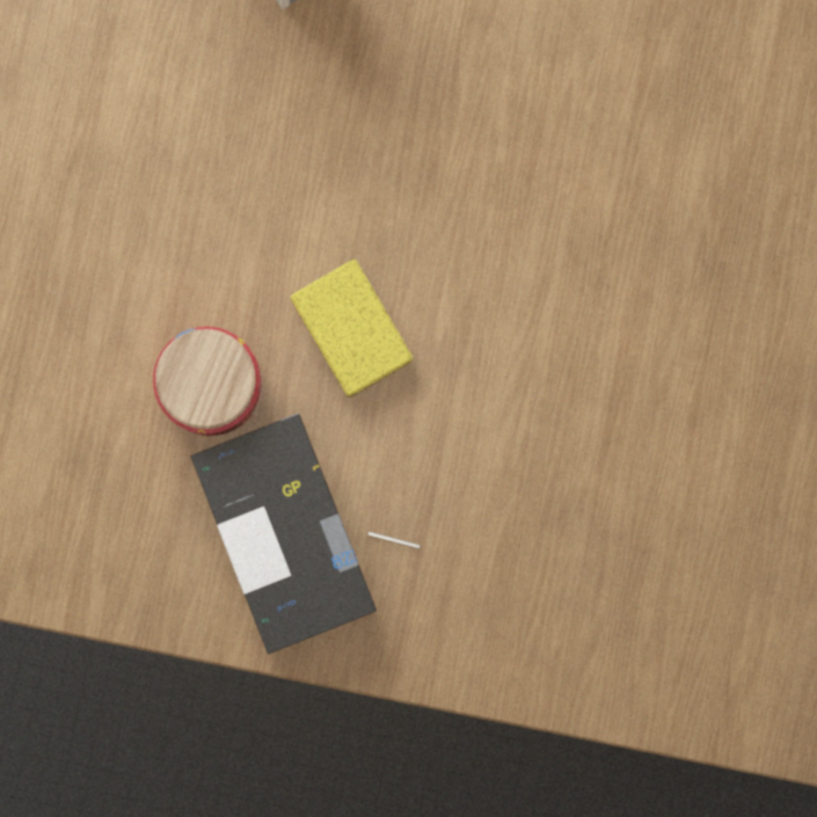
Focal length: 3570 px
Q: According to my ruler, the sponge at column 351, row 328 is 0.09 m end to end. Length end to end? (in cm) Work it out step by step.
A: Actual size ≈ 9.0 cm (from the question)
No estimate is needed, so the answer is 9.0 cm.
